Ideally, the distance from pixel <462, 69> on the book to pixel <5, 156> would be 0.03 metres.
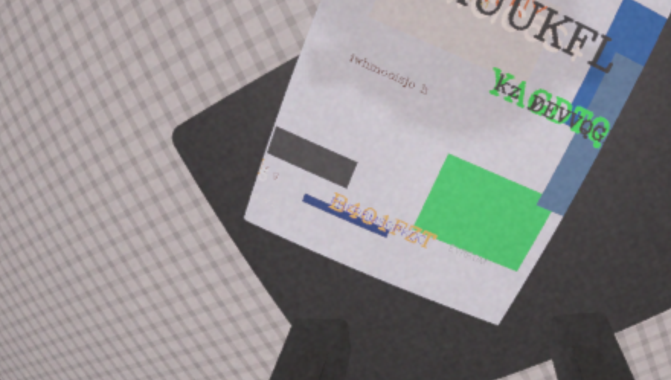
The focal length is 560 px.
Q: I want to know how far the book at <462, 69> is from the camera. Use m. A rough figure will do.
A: About 0.25 metres
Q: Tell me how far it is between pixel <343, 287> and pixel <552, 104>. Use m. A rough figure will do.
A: About 0.18 metres
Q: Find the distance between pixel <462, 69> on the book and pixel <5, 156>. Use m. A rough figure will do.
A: About 0.35 metres
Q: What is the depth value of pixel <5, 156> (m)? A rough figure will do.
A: About 0.39 metres
